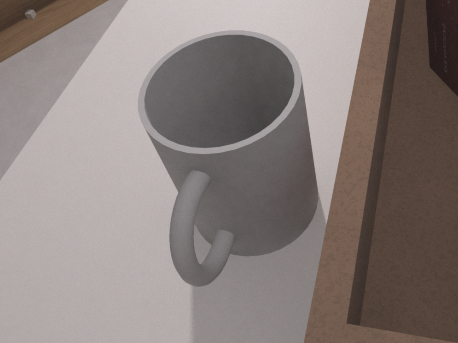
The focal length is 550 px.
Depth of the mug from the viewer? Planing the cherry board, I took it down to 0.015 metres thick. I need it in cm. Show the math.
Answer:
Physical size ≈ 6.7 cm
Edge pixels: (166, 168), (310, 136)
Size in the image = sqrt((310 - 166)^2 + (168 - 136)^2) = 148 px
Distance = focal length * physical size / size in the image = 550 * 6.7 / 148 = 24.9 cm
